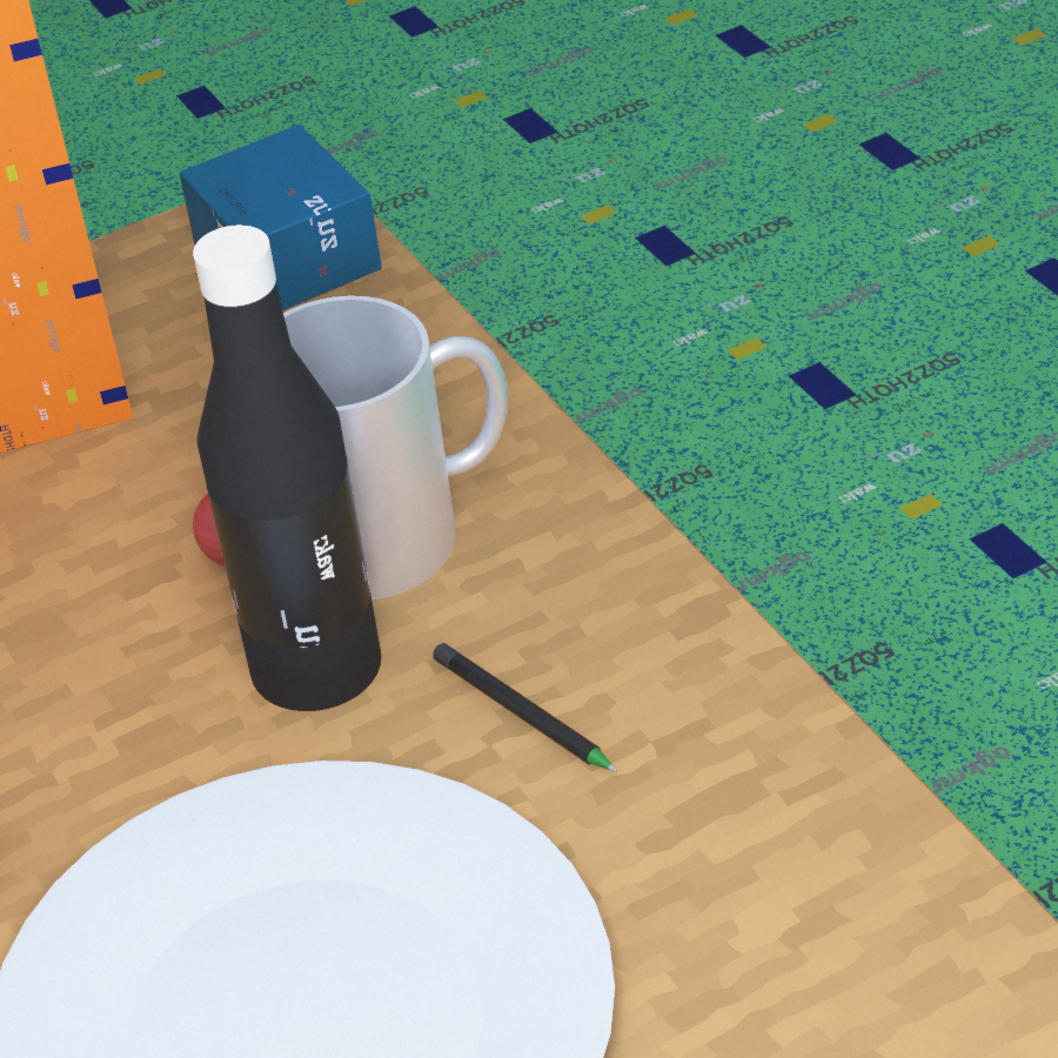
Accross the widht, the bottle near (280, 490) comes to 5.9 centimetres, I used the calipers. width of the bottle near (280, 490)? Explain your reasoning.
True size ≈ 5.9 cm (your figure)
No estimate is needed, so the answer is 5.9 cm.
